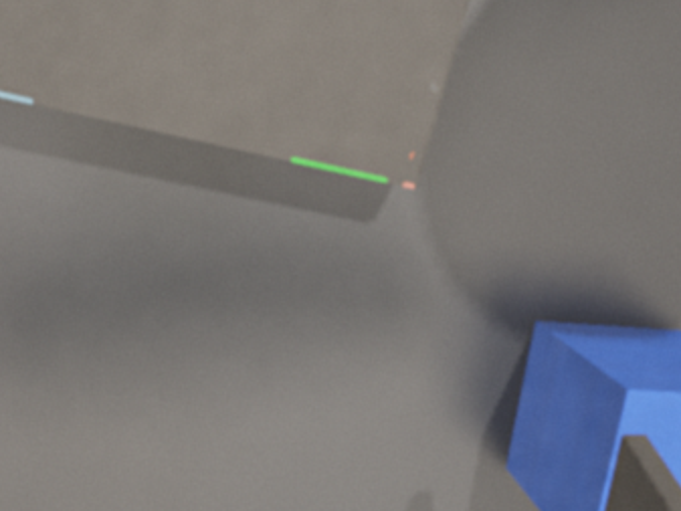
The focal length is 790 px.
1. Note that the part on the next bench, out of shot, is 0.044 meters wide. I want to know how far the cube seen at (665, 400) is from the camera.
0.142 meters
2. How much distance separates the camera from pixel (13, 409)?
0.153 meters
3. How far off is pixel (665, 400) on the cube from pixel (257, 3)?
0.098 meters
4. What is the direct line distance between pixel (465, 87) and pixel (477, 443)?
0.078 meters
